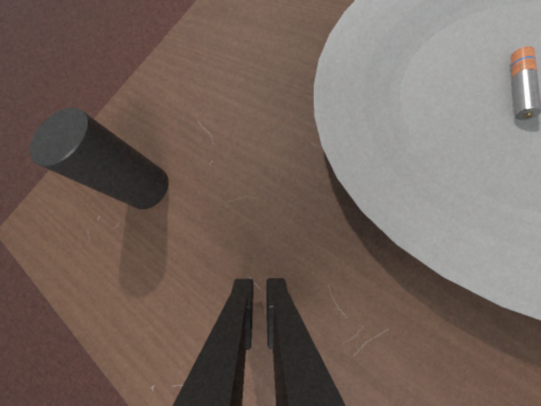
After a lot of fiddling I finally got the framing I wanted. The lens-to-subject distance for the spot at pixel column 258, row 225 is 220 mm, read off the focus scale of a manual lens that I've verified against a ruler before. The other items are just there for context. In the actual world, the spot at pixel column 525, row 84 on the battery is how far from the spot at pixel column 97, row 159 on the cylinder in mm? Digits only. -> 318
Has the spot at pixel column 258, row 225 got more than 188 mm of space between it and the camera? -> Yes.
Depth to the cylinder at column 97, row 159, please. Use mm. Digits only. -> 182
